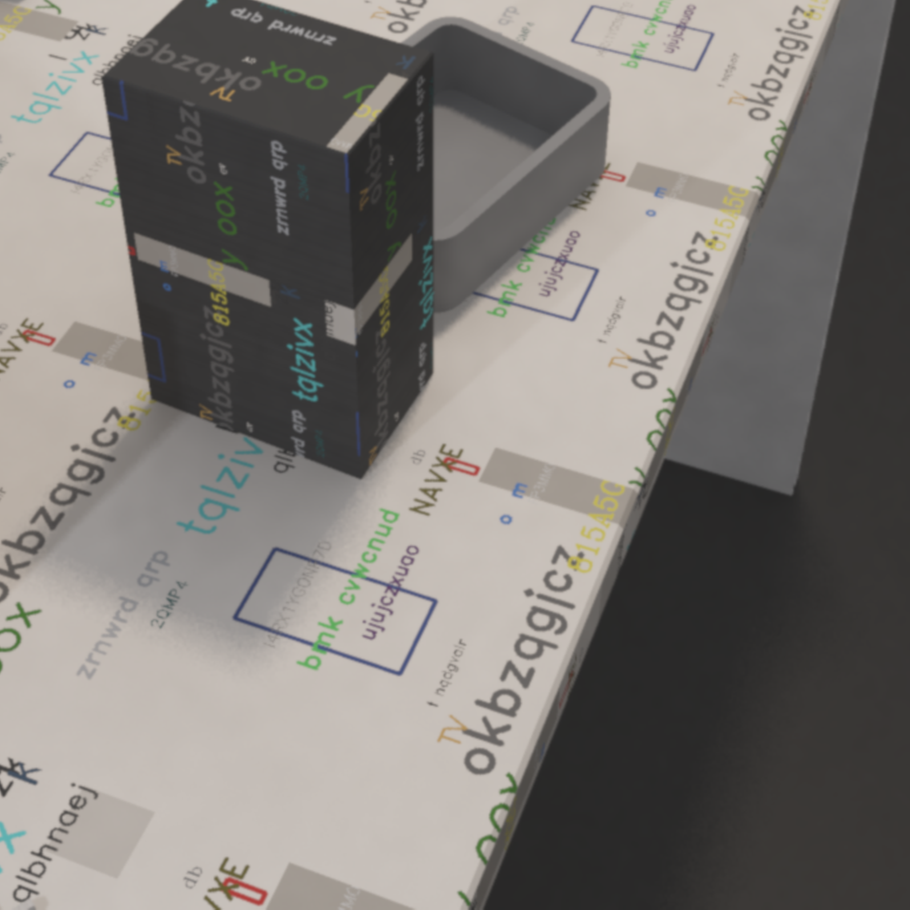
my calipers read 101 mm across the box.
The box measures 101 mm across.
